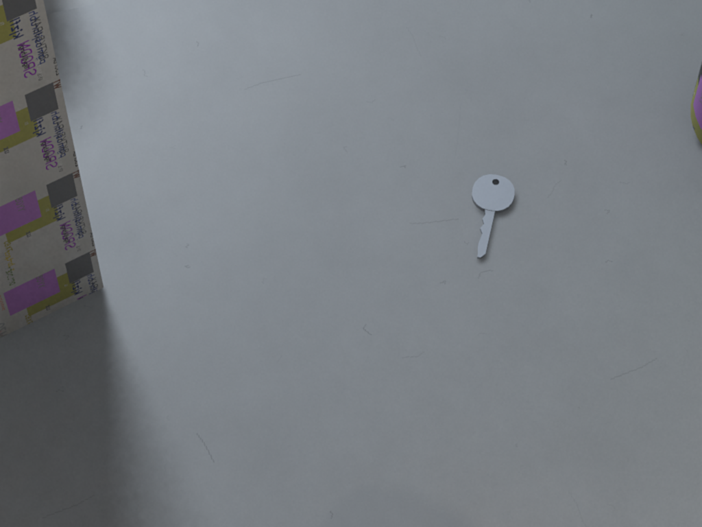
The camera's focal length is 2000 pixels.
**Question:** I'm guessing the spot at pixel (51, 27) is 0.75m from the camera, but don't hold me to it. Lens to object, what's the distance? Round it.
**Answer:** 1.17m

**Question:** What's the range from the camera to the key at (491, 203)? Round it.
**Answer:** 1.11m

